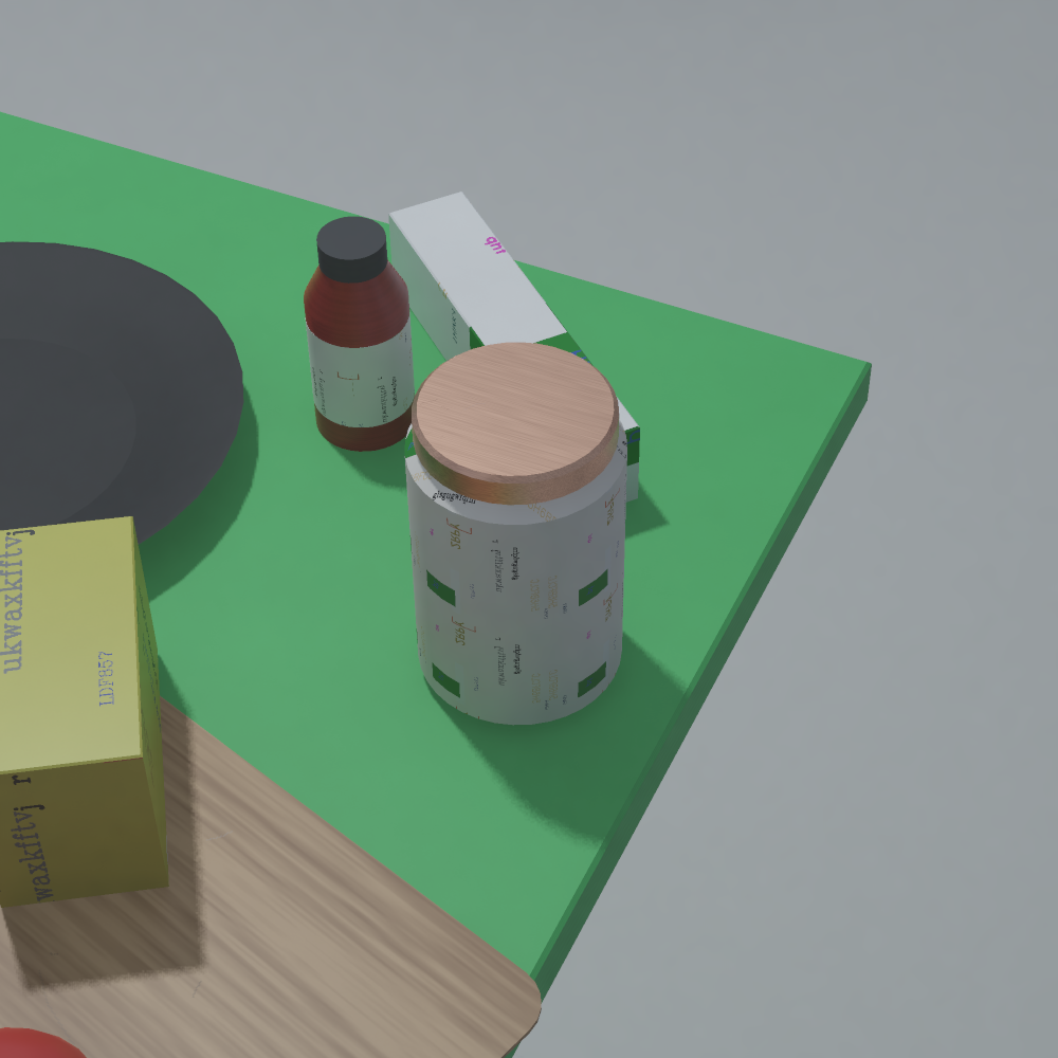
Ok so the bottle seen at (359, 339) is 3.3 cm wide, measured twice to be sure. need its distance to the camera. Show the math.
True span ≈ 3.3 cm (as stated)
Opposite edges: (306, 338), (410, 329)
Span in the image = √((410 − 306)² + (338 − 329)²) = 104 px
Focal length ≈ 2340 px
Depth = focal length × true span / span in the image = 2340 × 3.3 / 104 = 74.2 cm
